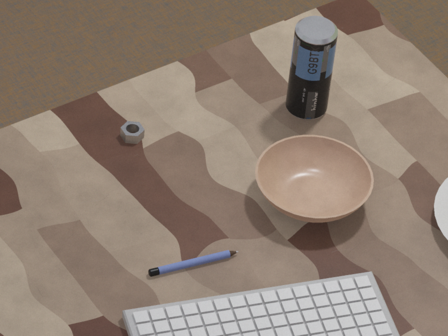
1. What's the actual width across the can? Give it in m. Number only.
0.05
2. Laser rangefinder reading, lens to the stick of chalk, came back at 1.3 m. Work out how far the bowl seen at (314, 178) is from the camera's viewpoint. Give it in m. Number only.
2.82
